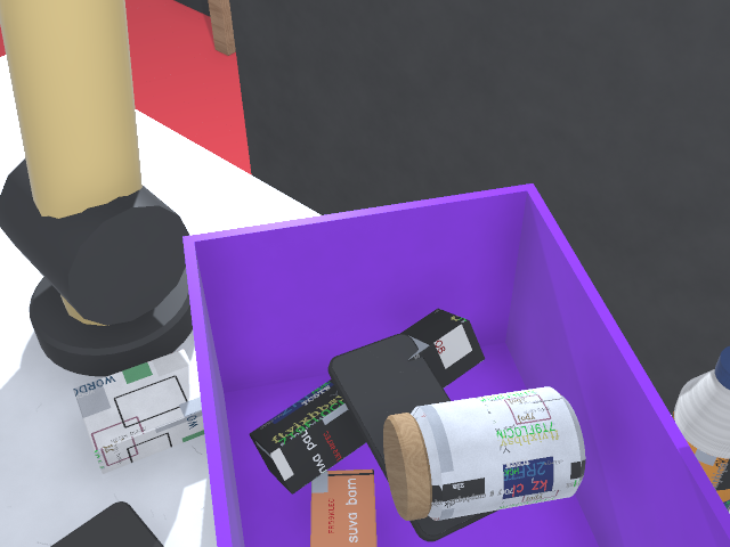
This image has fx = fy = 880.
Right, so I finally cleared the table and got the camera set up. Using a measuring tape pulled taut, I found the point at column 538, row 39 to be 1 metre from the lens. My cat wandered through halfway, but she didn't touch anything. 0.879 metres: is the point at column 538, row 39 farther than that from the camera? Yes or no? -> yes
